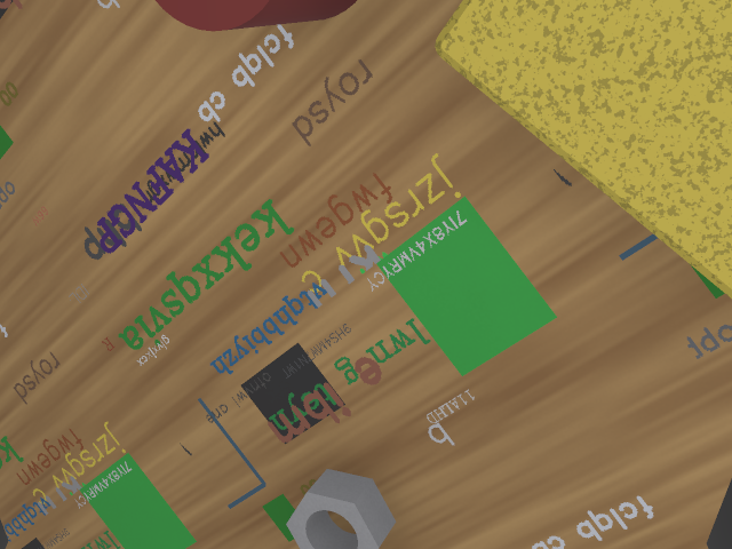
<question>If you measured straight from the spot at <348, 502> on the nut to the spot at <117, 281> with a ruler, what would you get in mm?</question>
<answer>99 millimeters.</answer>
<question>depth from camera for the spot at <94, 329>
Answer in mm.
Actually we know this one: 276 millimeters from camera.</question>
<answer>276 millimeters.</answer>
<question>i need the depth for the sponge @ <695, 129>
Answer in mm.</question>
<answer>161 millimeters.</answer>
